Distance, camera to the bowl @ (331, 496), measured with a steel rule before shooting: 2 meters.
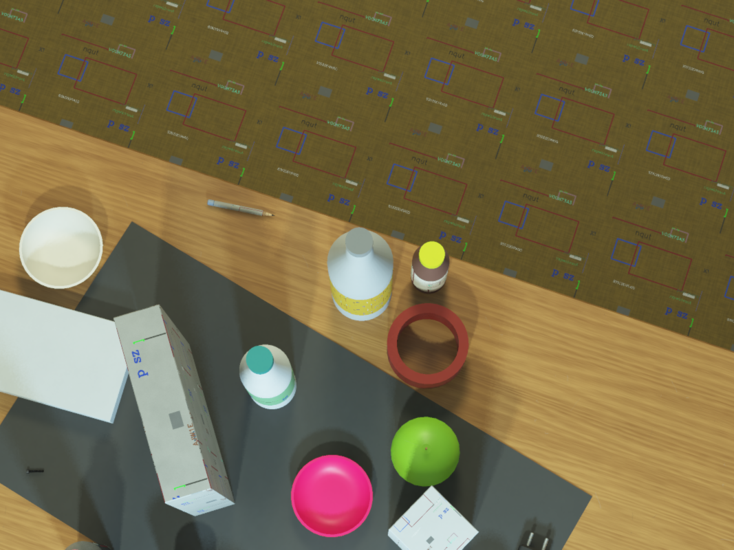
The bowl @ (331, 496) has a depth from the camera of 2 meters.
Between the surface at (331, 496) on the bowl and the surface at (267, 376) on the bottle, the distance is 0.2 meters.
